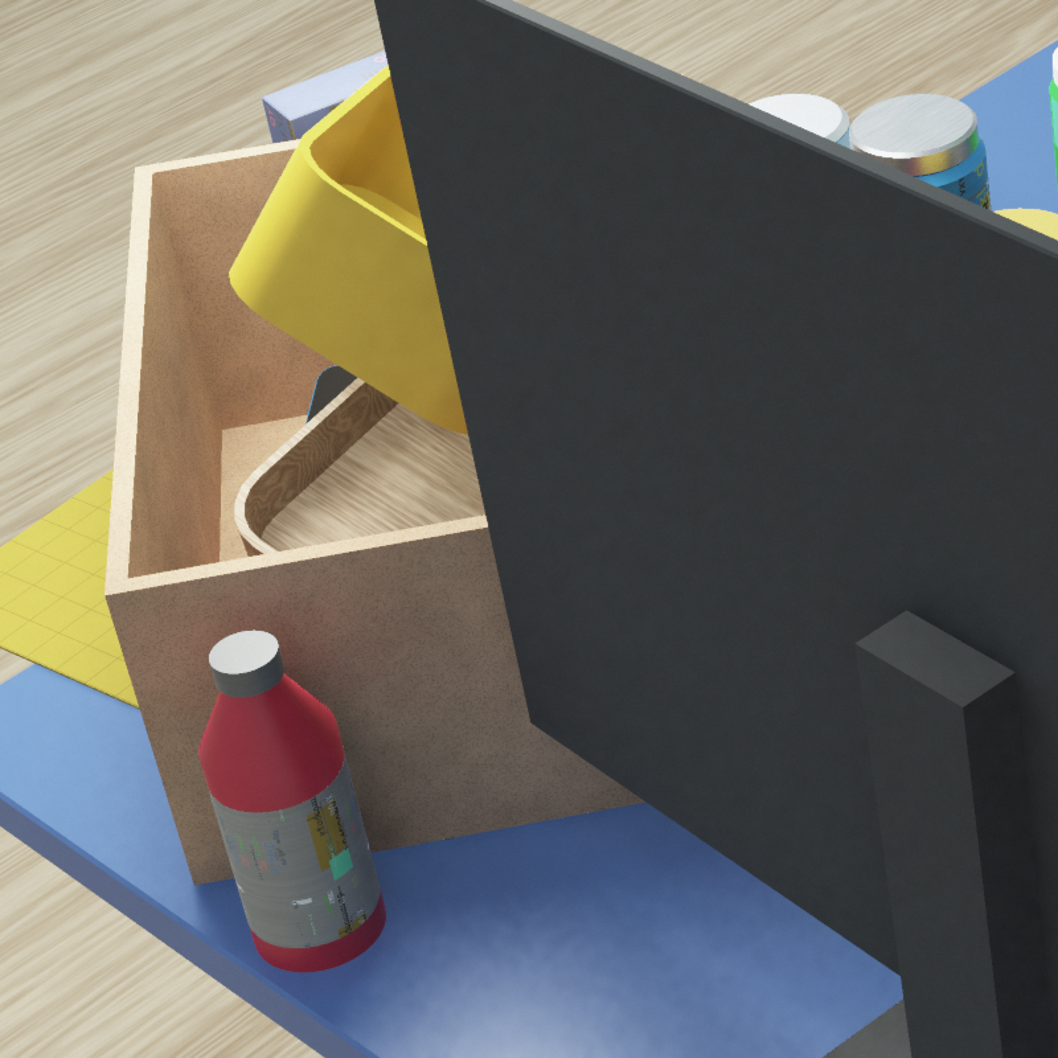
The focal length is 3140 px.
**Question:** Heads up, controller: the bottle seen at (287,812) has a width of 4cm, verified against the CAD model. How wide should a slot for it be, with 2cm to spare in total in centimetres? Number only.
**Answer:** 6

